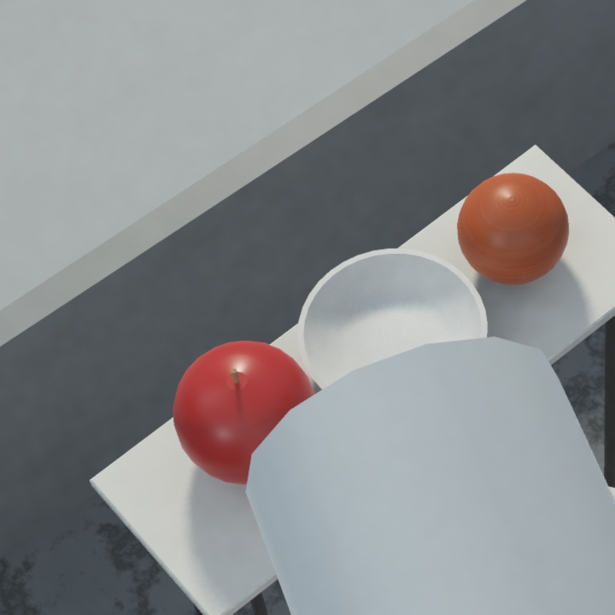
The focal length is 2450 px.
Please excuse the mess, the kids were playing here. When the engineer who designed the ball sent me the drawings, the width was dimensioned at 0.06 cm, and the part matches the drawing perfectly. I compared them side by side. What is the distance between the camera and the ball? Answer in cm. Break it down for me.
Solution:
0.06 cm can't be right, so I'll go by the picture.
Actual size: about 5.6 cm
Edges: (457, 228), (568, 228)
Size in the image = 568 - 457 = 111 px
Distance from the camera = focal length * actual size / size in the image = 2450 * 5.6 / 111 = 123.6 cm
